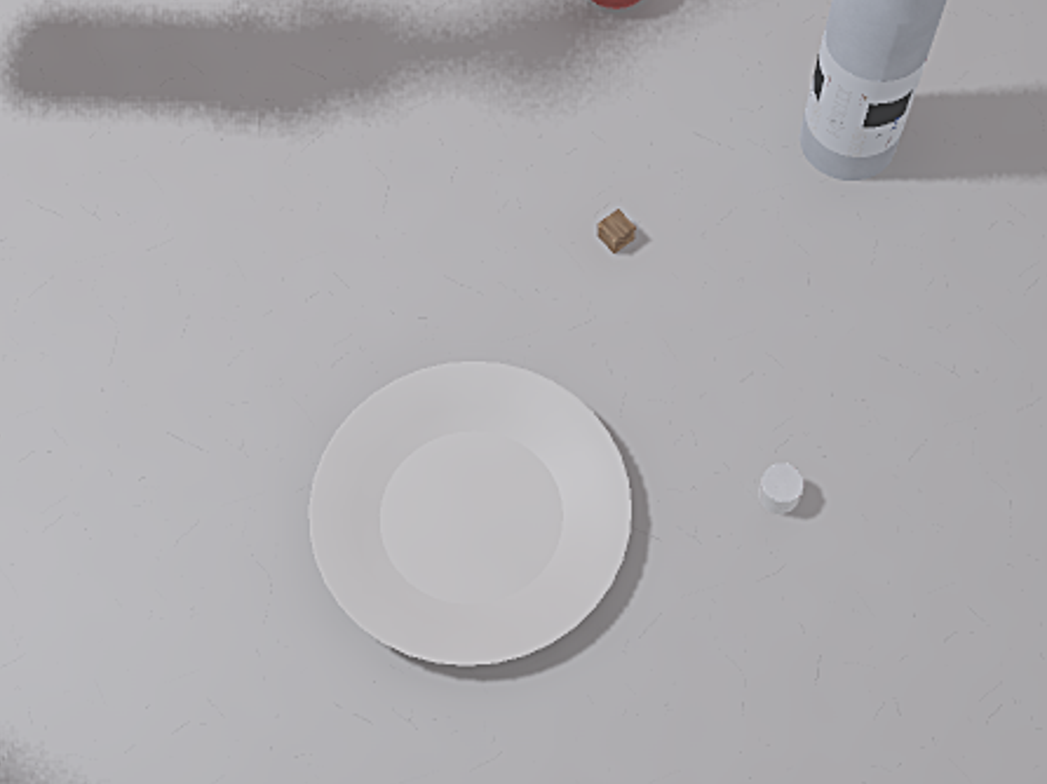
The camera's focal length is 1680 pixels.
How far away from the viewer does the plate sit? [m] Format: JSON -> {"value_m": 1.37}
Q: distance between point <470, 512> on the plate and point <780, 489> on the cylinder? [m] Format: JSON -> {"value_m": 0.25}
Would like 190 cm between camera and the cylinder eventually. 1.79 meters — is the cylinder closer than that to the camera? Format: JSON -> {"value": true}
